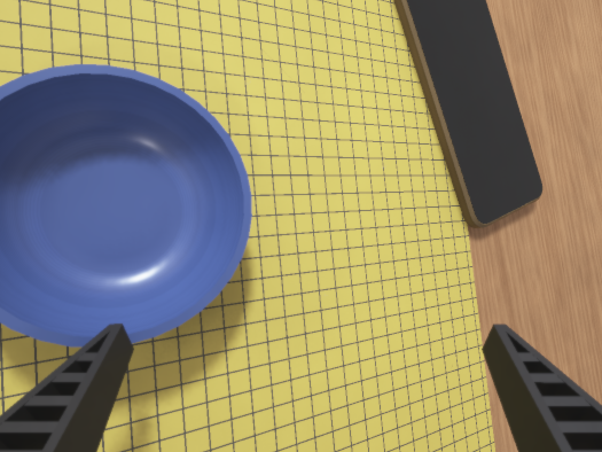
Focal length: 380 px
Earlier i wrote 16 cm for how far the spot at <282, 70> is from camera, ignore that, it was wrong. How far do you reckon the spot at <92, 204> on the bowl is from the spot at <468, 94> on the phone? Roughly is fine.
20 cm
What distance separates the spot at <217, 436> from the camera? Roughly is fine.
15 cm
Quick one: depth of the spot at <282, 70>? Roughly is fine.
18 cm
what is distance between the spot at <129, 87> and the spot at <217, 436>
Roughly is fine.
13 cm
